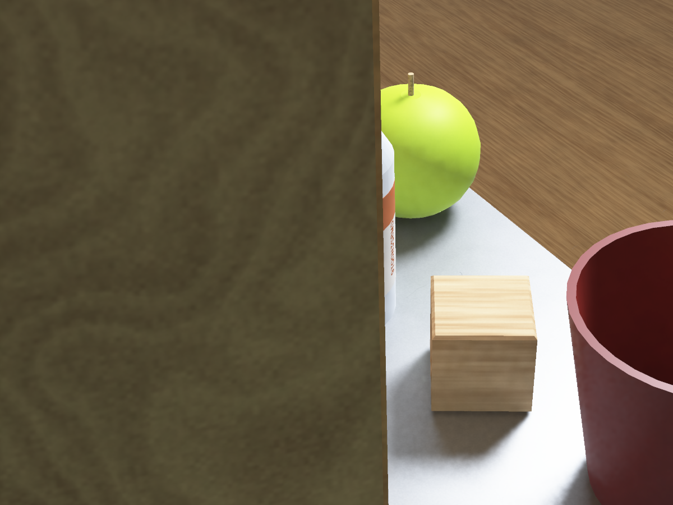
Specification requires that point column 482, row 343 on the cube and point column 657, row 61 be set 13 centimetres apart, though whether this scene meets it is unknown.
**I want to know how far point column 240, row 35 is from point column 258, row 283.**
5.9 centimetres

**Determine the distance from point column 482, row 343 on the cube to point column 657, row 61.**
178.7 centimetres

